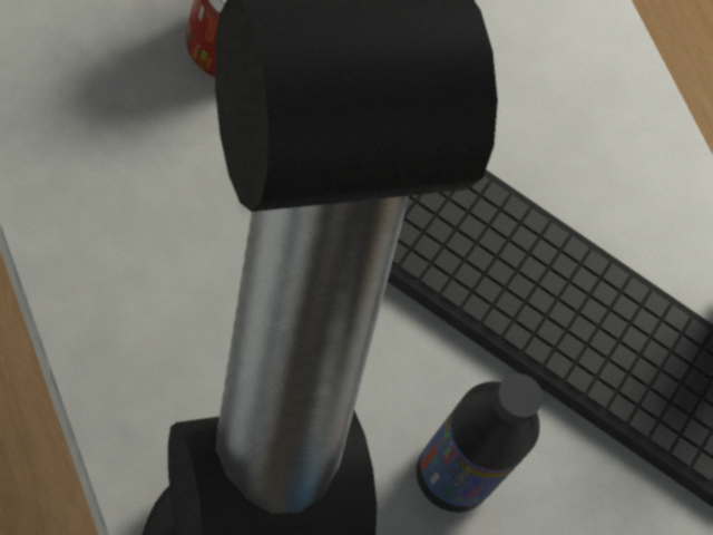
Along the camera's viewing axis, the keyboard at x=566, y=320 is 126.3 centimeters out.
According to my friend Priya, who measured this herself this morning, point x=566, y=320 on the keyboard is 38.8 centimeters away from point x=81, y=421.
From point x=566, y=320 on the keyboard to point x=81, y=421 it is 38.8 centimeters.
